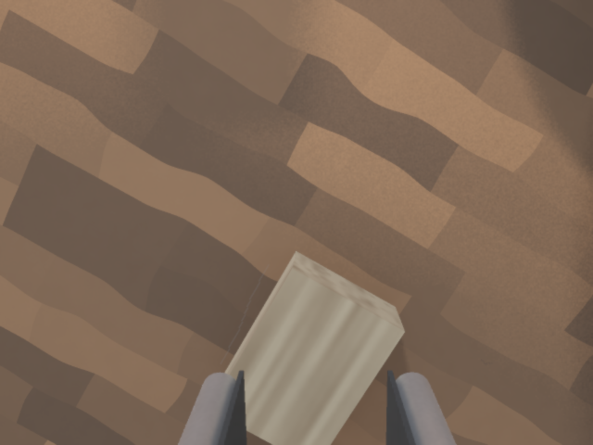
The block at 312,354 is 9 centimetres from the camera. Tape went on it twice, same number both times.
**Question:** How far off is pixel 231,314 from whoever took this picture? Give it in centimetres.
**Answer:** About 10 centimetres.

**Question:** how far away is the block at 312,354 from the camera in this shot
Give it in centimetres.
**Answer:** 9 centimetres.

